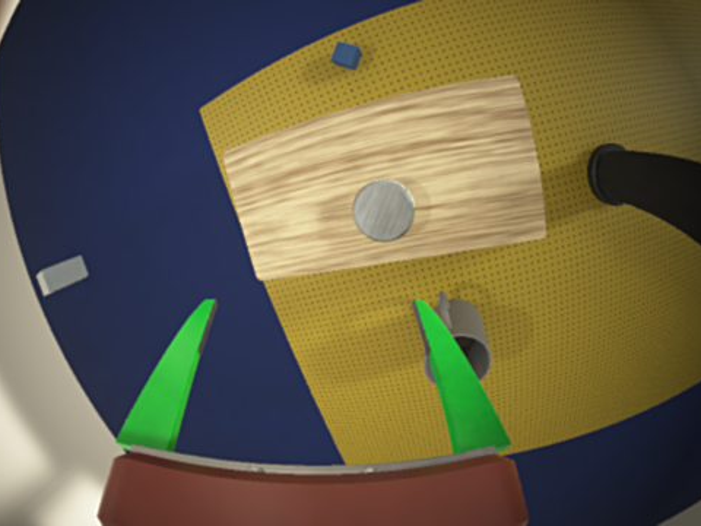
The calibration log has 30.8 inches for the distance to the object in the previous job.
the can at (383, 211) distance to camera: 16 inches
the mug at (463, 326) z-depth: 14.8 inches
